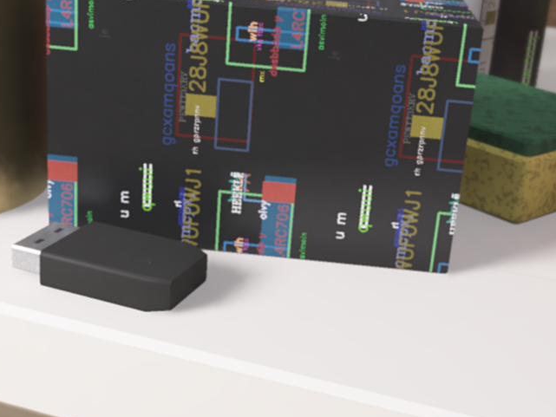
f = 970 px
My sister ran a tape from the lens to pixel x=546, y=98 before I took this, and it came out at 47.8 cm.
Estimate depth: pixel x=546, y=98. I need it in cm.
47.8 cm
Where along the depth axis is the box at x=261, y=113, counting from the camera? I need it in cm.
34.5 cm
